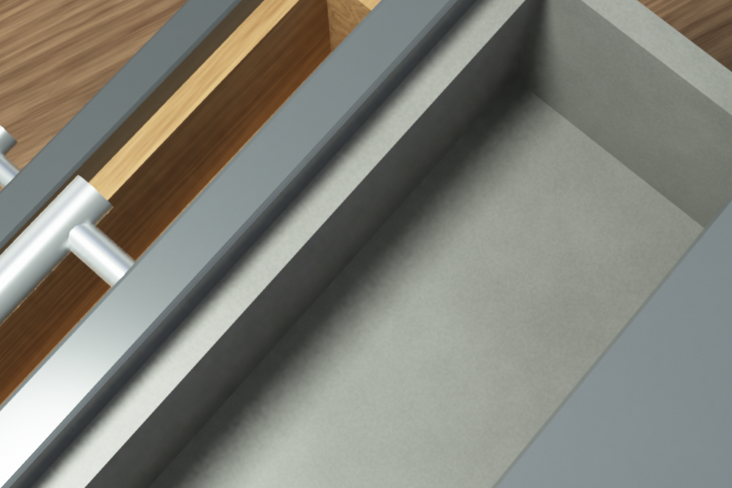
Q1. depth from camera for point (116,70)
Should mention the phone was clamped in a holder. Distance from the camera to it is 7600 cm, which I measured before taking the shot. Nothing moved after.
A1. It looks closer to 50.7 cm, so I'd double-check that 7600 cm.

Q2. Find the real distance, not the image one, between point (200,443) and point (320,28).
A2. 15.7 cm

